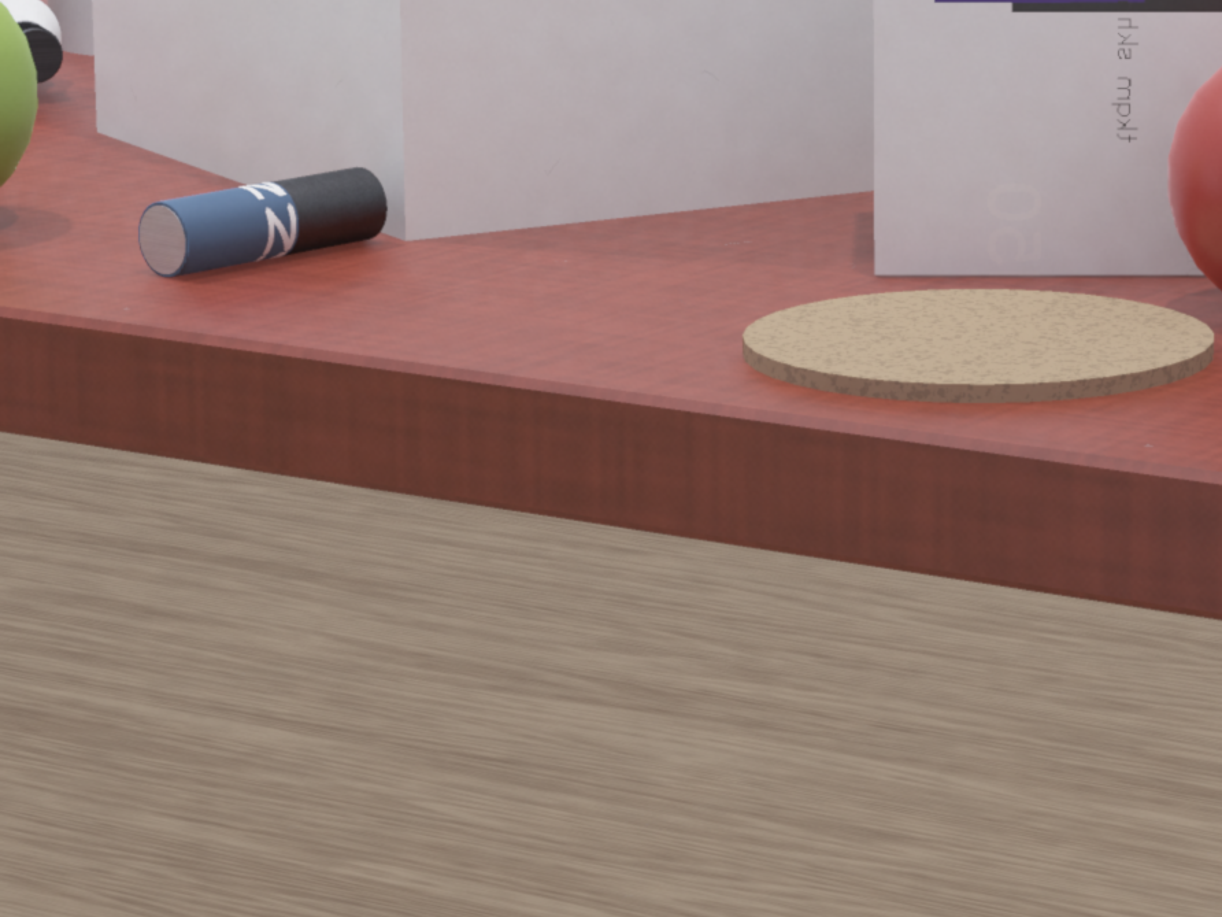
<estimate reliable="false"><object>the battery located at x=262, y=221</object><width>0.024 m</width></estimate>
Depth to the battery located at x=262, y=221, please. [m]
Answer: 1.131 m.
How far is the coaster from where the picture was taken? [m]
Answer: 1.021 m.
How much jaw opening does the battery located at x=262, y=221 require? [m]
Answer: 0.018 m.
